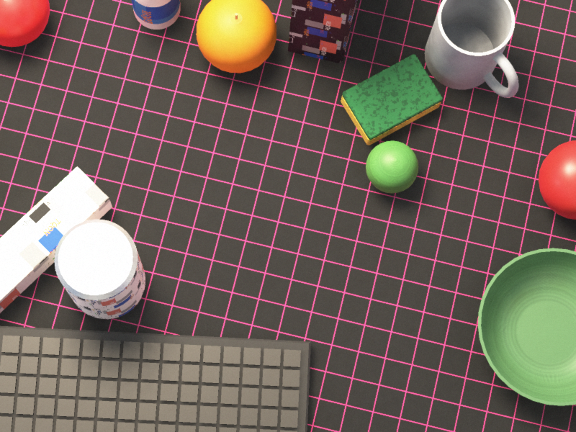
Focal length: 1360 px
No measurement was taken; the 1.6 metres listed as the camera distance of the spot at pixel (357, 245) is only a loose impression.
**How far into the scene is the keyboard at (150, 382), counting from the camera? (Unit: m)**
1.28 metres or so.

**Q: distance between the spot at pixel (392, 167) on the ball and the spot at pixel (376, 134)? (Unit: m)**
Straight line: 0.05 metres.

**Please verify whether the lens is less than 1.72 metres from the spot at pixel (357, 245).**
Yes

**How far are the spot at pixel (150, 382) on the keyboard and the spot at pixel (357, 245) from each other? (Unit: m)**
Around 0.24 metres.

